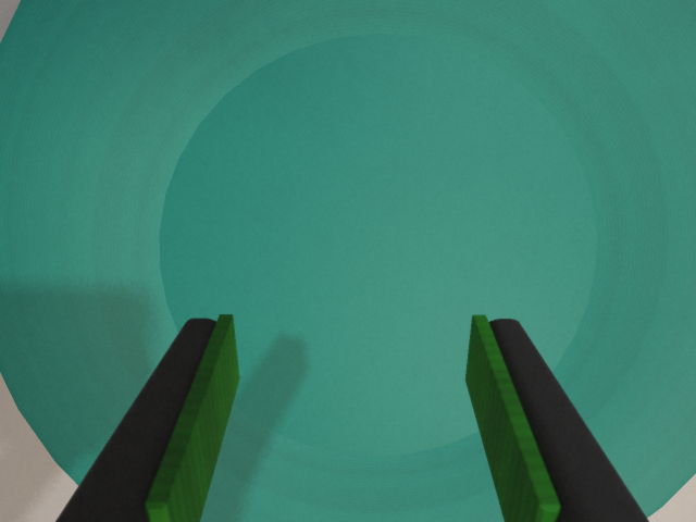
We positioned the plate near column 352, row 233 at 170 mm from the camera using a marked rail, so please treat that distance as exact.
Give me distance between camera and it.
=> The camera is 170 mm from the plate near column 352, row 233.
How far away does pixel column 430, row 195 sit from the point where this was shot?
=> 167 mm from the camera.
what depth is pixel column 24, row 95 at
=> The camera is 148 mm from pixel column 24, row 95.
